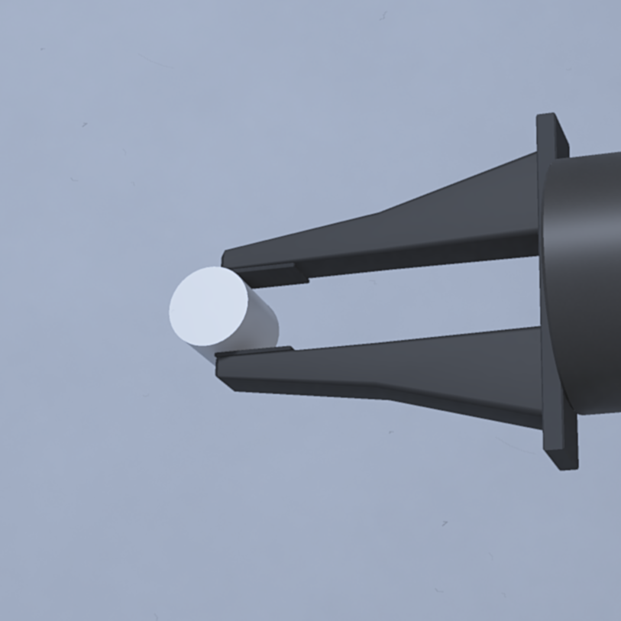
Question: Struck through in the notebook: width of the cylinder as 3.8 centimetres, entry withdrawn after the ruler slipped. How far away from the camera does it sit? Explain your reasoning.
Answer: True size ≈ 2.9 cm
Opposite edges: (182, 281), (253, 348)
Size in pixels = sqrt((253 - 182)^2 + (348 - 281)^2) = 98 px
Focal length ≈ 1670 px
Depth = focal length * true size / size in pixels = 1670 * 2.9 / 98 = 49.4 cm
